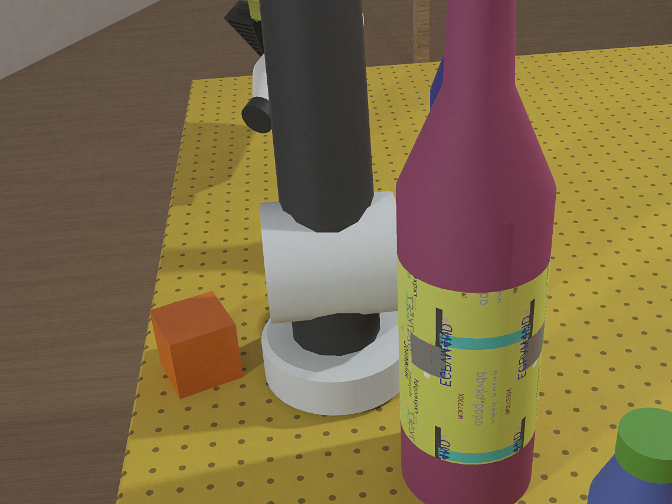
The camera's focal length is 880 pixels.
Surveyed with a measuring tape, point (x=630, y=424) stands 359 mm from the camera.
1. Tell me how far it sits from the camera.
It's 359 mm, as stated.
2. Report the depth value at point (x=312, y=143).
That's 502 mm.
